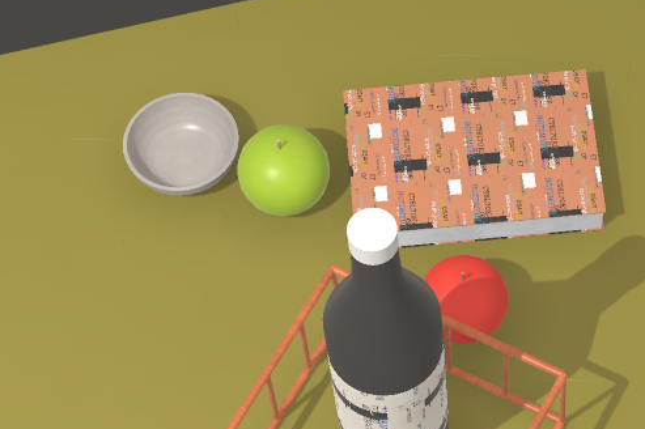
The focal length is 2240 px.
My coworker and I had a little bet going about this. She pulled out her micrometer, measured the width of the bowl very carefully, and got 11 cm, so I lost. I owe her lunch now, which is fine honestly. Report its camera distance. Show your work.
True size ≈ 11.0 cm (as stated)
Endpoints: (123, 143), (237, 143)
Size in the image = 237 - 123 = 114 px
Depth = focal length * true size / size in the image = 2240 * 11.0 / 114 = 216.1 cm
